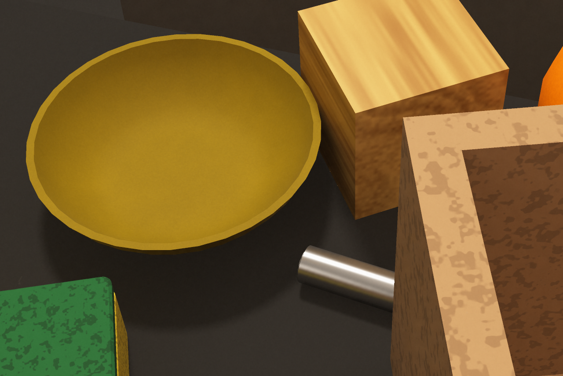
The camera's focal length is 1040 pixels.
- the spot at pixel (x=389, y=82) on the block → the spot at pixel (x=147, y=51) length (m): 0.117
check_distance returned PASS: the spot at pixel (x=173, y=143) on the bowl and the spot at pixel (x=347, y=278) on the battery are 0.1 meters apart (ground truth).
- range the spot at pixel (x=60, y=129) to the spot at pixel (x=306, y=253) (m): 0.112
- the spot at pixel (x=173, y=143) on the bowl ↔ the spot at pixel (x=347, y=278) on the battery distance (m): 0.1
